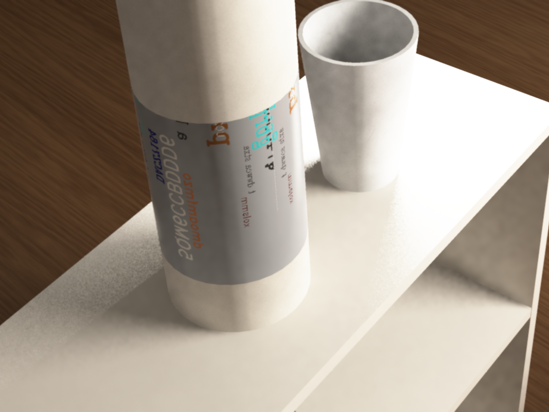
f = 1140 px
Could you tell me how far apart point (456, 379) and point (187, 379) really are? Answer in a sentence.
They're about 306 mm apart.
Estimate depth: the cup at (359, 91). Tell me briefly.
686 mm from the camera.
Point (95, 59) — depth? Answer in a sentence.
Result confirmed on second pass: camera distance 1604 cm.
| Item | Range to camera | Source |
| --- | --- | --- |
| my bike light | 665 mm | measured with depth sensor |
I think there's been a mix-up: it looks like 1604 mm, not 1604 cm.
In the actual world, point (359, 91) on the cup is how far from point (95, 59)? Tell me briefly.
Around 976 mm, point to point.
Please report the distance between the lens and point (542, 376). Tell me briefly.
Close to 1139 mm.
